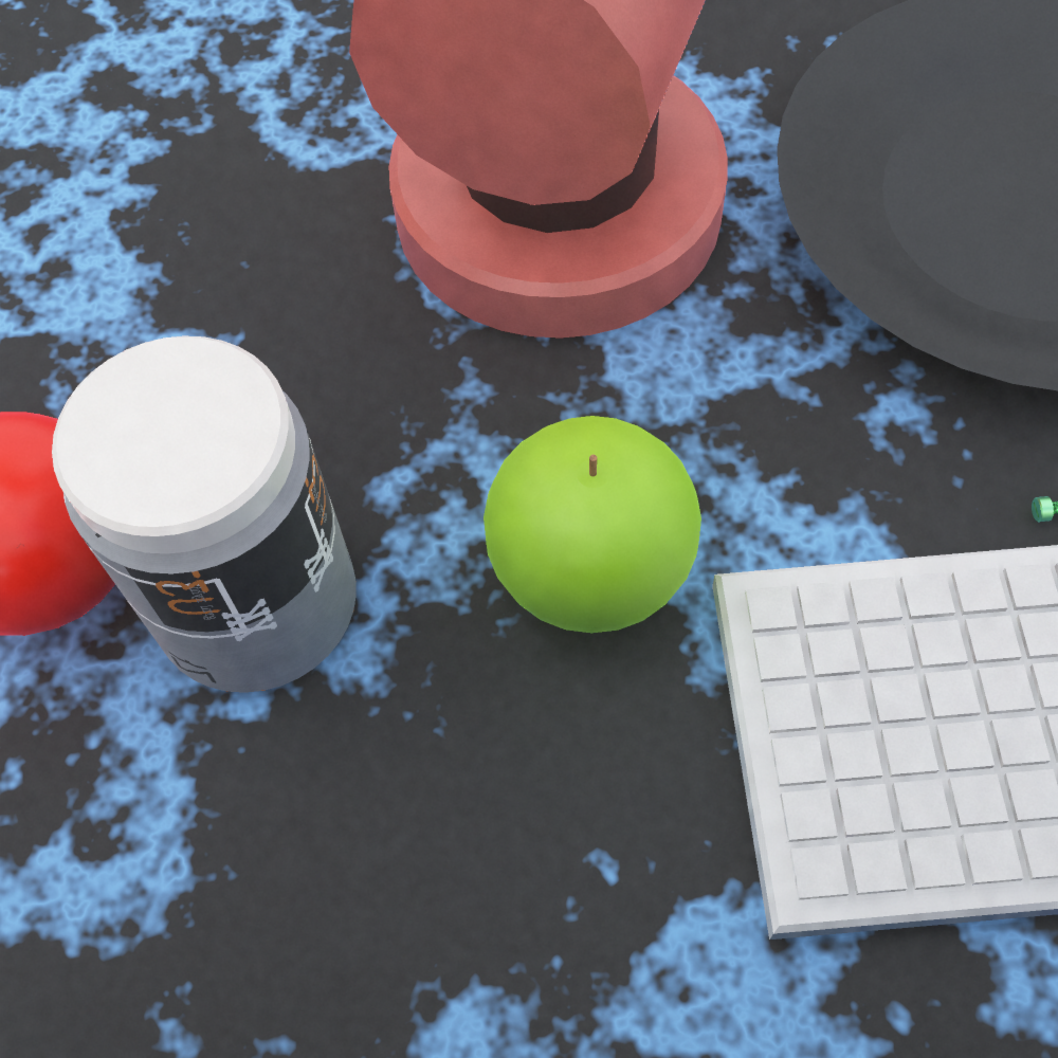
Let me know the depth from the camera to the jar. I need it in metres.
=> About 0.376 meters.
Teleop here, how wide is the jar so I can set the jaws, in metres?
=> About 0.074 meters.
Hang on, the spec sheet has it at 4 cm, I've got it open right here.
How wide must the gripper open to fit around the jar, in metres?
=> 0.04 meters.
